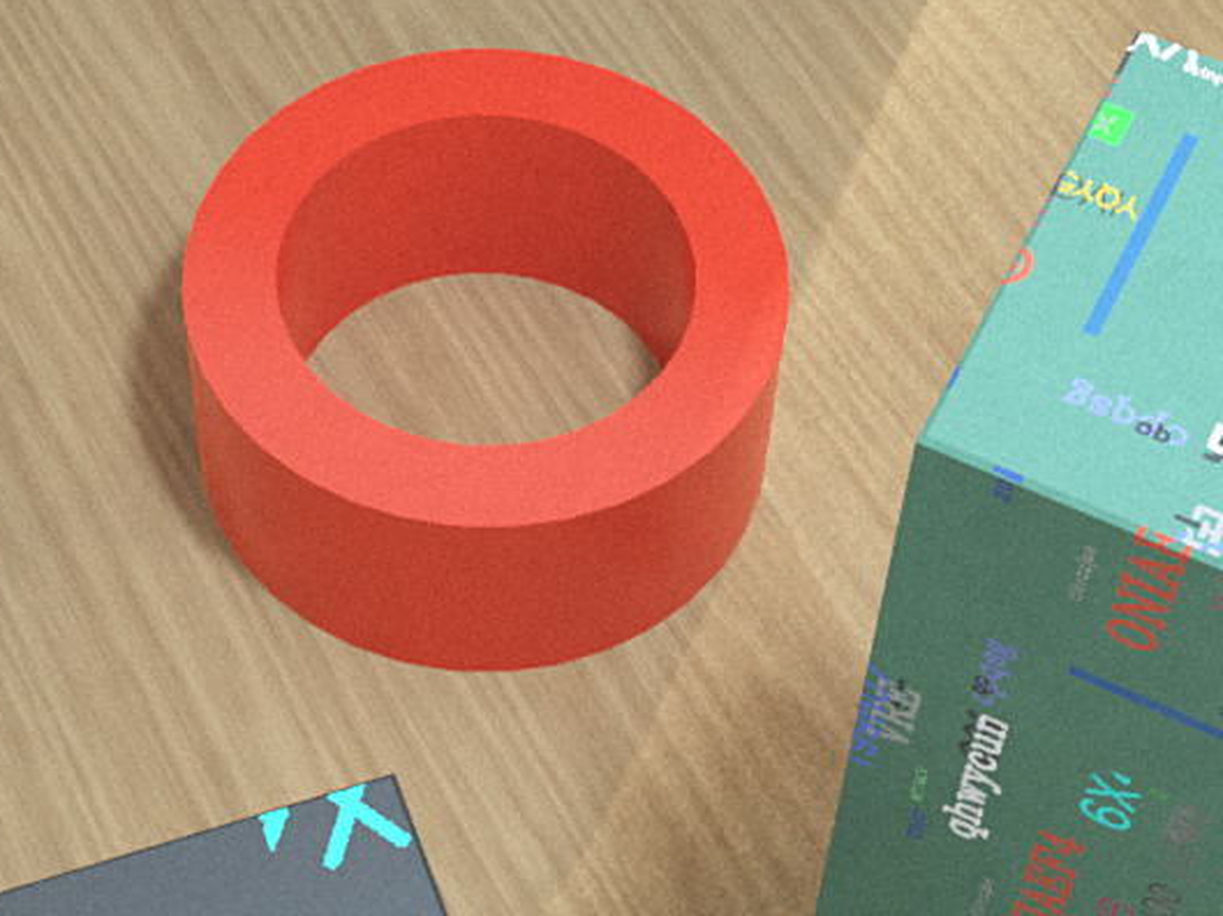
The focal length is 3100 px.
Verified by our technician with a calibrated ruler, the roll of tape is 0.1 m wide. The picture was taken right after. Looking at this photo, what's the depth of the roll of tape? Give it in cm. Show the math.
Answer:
Actual span = 10.0 cm (given)
Edge pixels: (190, 360), (780, 360)
Span in pixels = 780 − 190 = 590 px
Depth = focal length × actual span ÷ span in pixels = 3100 × 10.0 ÷ 590 = 52.5 cm
